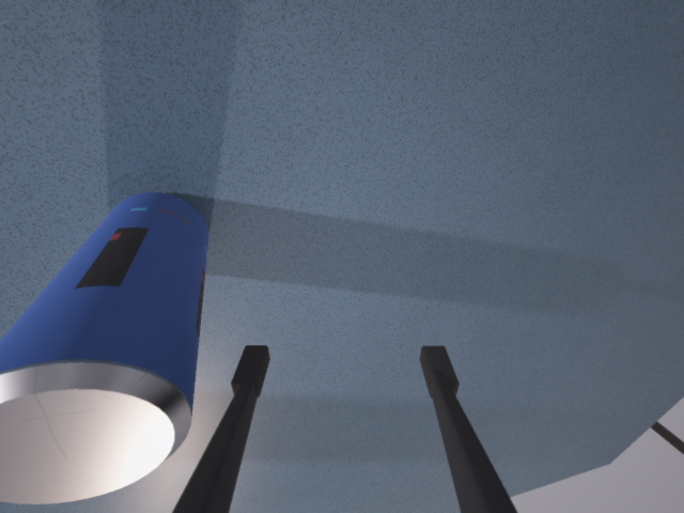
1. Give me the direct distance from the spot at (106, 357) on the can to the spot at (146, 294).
around 2.8 centimetres
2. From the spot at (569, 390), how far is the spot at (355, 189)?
around 60.1 centimetres
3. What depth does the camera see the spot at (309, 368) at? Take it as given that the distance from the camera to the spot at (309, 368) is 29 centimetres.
29 centimetres
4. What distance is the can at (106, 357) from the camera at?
around 7.3 centimetres
